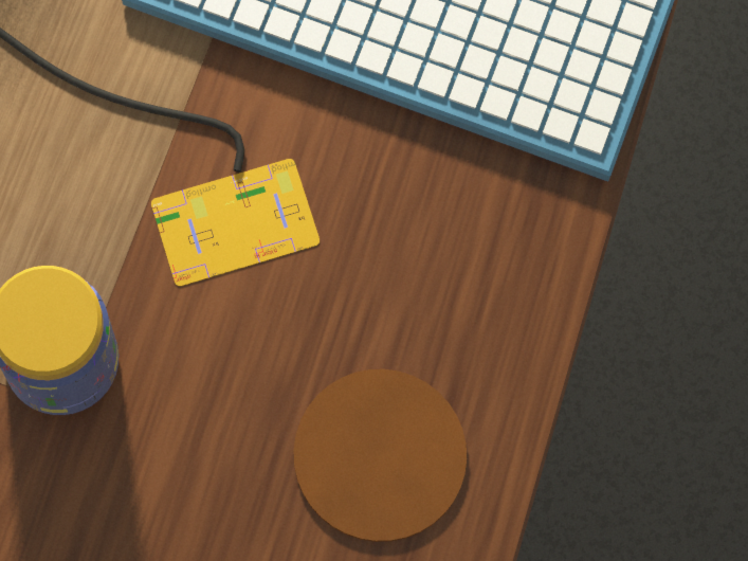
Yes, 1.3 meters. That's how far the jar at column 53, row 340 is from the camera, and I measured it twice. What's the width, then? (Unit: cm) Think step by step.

Depth: about 130.0 cm (your figure)
Edge pixels: (0, 366), (107, 313)
Span in pixels = sqrt((107 - 0)^2 + (366 - 313)^2) = 119 px
Focal length: about 2450 px
Real span = depth * span in pixels / focal length = 130.0 * 119 / 2450 = 6.3 cm
